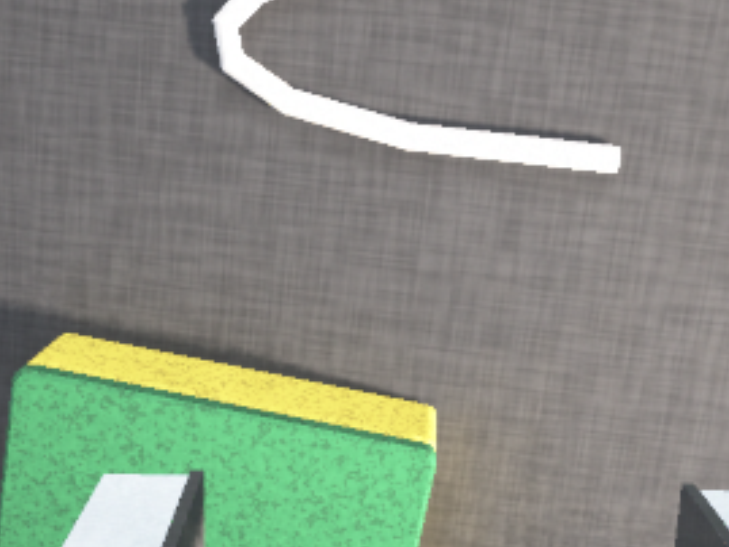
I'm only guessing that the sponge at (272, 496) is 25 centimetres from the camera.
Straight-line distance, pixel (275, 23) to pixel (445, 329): 8 centimetres.
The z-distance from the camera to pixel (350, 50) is 23 centimetres.
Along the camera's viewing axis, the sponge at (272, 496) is 23 centimetres out.
